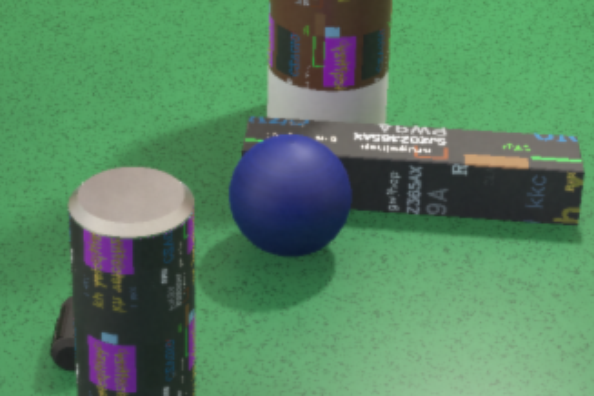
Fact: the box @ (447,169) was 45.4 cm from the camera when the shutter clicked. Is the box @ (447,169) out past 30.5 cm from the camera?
Yes.
